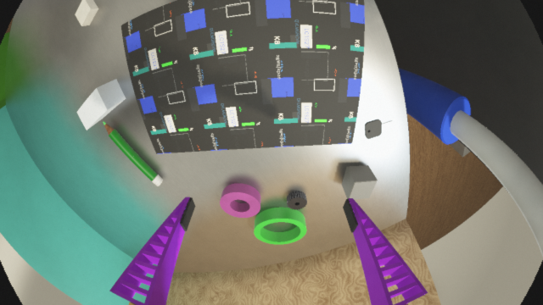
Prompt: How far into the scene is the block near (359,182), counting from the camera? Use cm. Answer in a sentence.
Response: It's roughly 22.5 cm from the lens.

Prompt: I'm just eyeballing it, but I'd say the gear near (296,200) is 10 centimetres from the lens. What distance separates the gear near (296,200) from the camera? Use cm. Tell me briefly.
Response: About 27.5 cm.

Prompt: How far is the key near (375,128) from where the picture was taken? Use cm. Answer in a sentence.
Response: The camera is 21.4 cm from the key near (375,128).

